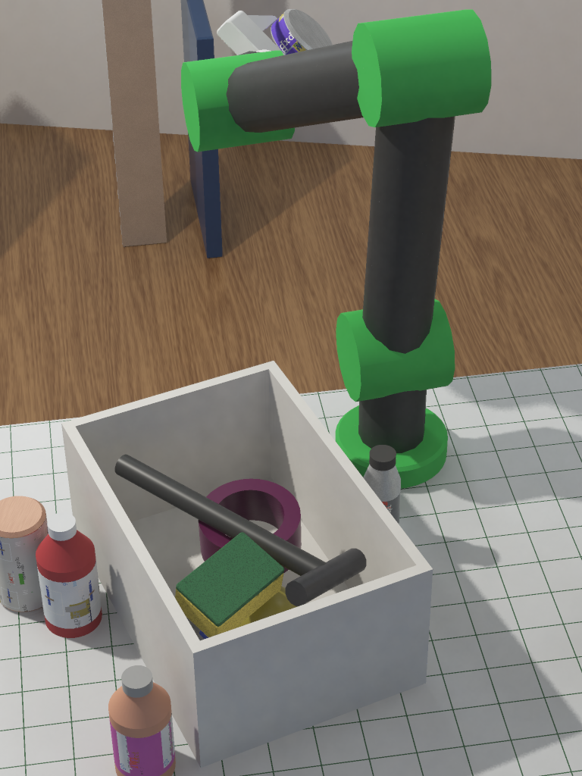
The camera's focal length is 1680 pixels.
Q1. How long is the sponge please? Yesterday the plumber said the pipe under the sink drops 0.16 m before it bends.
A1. ~0.1 m

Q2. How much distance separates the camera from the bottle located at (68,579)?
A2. ~1.79 m

